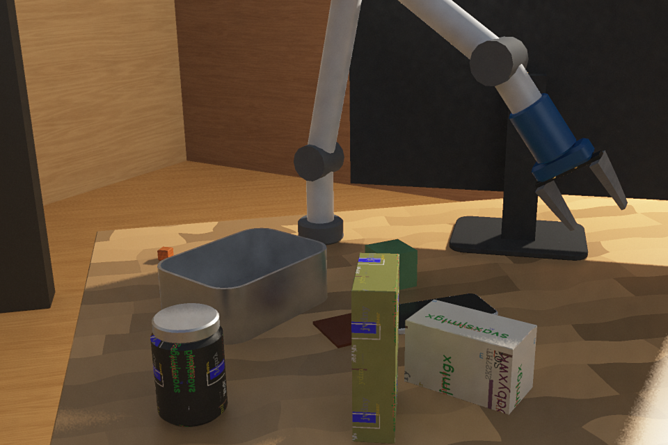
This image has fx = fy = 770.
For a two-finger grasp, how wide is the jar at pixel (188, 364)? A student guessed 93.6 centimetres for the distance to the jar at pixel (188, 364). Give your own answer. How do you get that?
Depth ≈ 78.2 cm
Endpoints: (153, 367), (224, 362)
Size in the image = √((224 − 153)² + (367 − 362)²) = 71 px
Actual size = depth × size in the image / focal length = 78.2 × 71 / 770 = 7.2 cm
